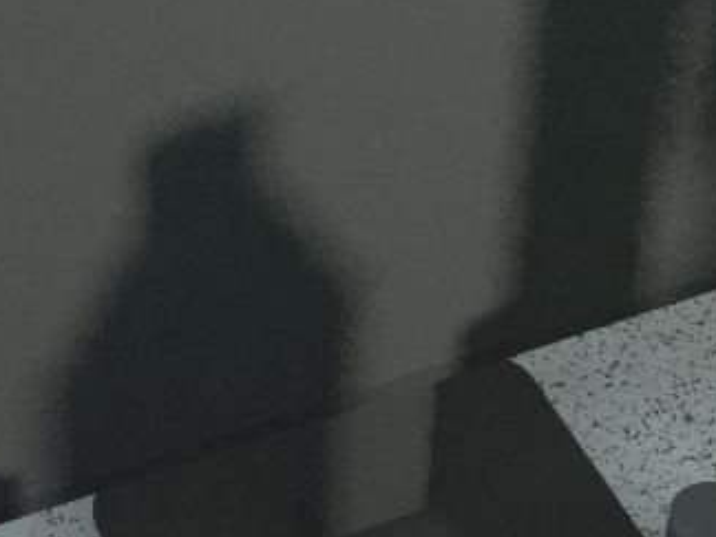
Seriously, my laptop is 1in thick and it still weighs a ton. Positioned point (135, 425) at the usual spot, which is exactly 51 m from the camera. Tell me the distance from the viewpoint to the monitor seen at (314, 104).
47.8in.

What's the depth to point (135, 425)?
That 51 m doesn't fit this picture. I'd estimate 50.9in.

